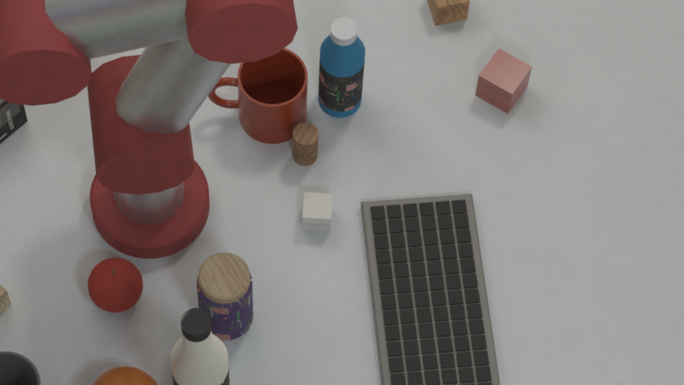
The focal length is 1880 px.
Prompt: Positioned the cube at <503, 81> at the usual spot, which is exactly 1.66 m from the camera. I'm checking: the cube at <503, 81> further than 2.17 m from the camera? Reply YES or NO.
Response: NO

